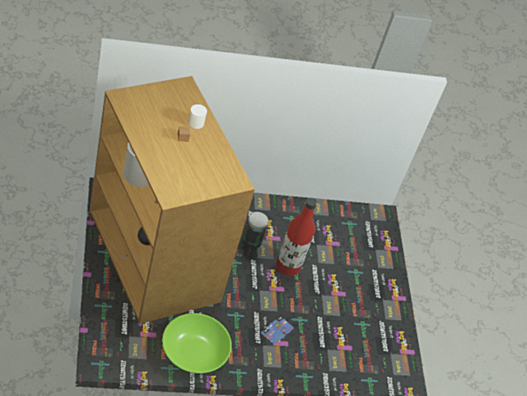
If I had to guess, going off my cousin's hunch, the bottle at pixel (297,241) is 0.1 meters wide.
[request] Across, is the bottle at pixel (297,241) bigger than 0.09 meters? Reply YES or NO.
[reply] NO.
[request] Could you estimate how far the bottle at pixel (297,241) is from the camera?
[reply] 3.14 meters.
